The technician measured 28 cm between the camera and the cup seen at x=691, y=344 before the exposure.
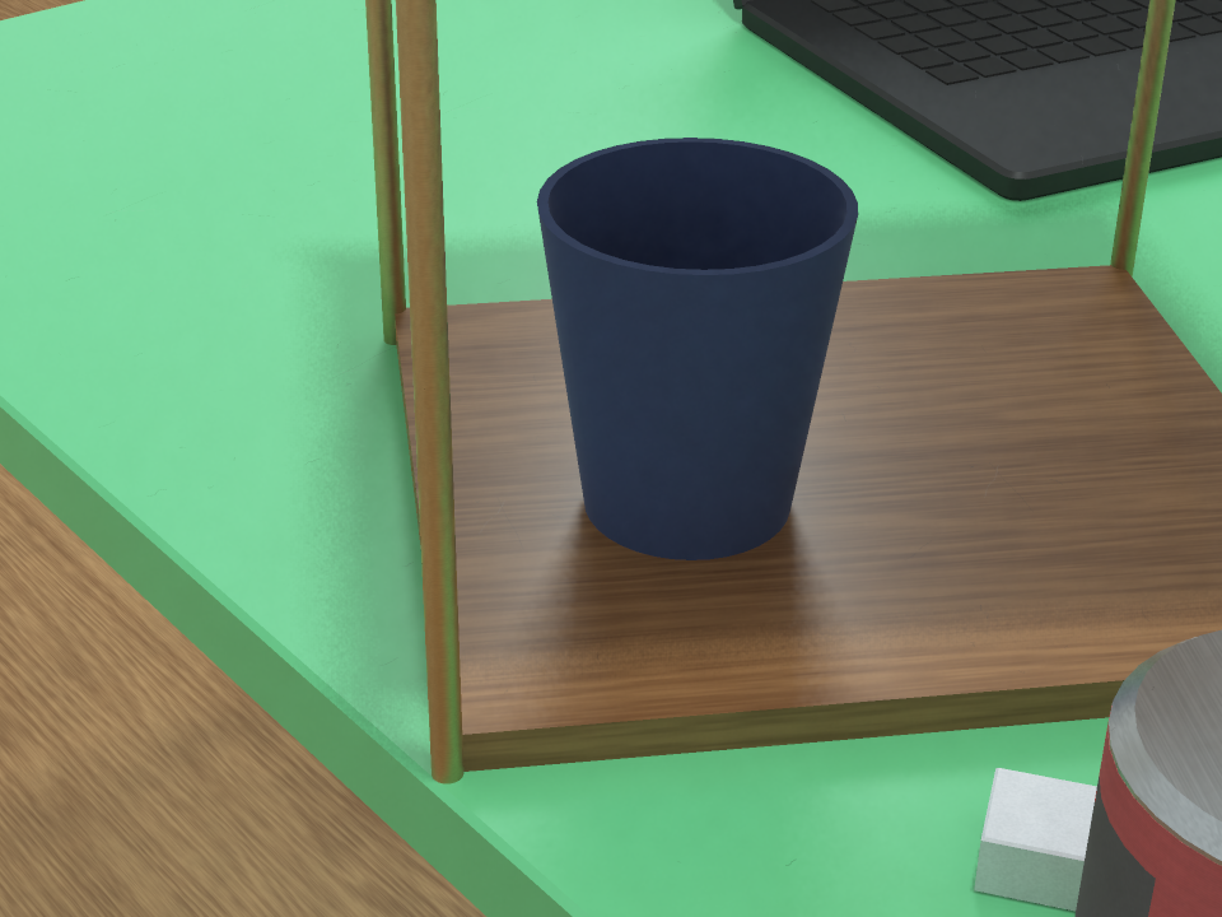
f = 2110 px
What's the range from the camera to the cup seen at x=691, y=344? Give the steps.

Distance ≈ 28.0 cm (as stated)
No estimate is needed, so the answer is 28.0 cm.
